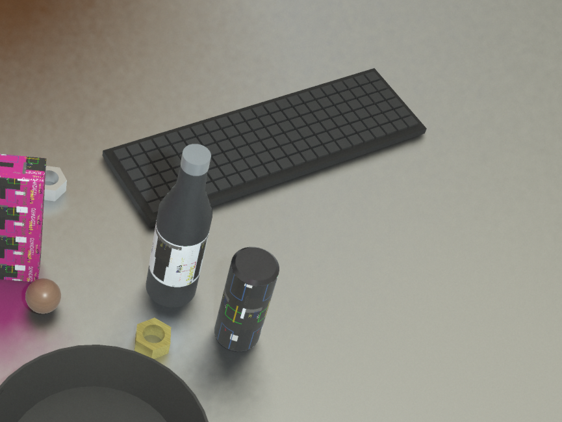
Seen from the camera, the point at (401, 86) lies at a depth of 5.6 ft.
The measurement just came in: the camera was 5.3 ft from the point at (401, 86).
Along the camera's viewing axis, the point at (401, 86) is 5.3 ft out.
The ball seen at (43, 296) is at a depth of 4.1 ft.
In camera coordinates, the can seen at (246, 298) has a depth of 4 ft.
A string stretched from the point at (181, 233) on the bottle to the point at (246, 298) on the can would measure 0.3 ft.
